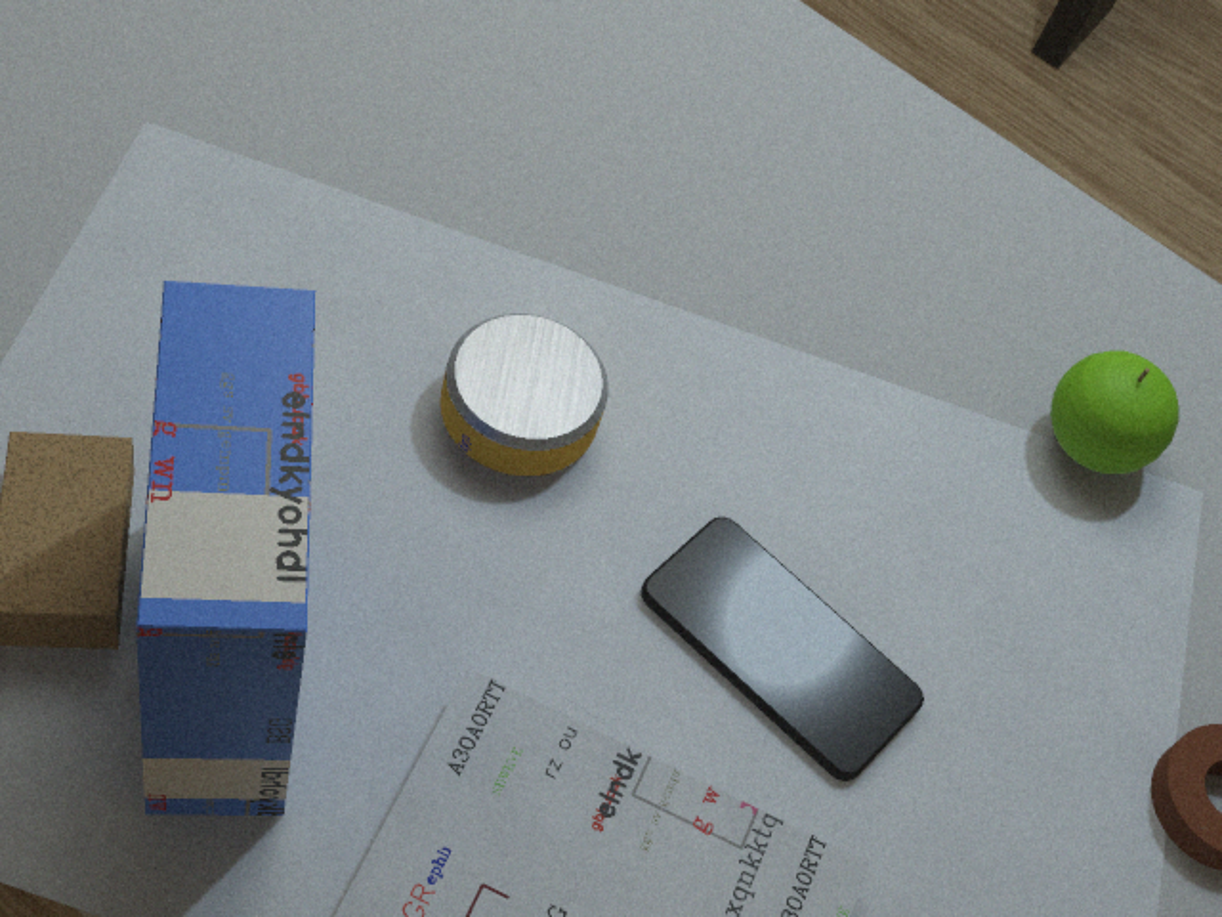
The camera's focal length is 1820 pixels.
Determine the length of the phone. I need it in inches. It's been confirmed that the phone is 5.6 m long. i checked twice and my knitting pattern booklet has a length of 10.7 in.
5.6 m can't be right. It looks like about 5.6 in.
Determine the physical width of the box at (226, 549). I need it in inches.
Roughly 2.4 in.
